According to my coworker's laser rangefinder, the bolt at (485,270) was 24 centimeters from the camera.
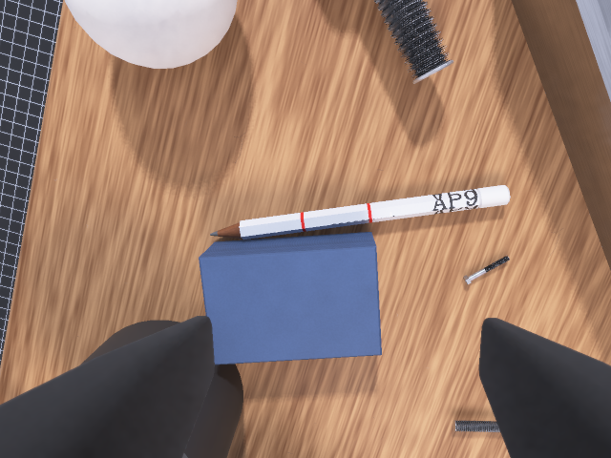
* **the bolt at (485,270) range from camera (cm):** 24
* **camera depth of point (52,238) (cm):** 25.3
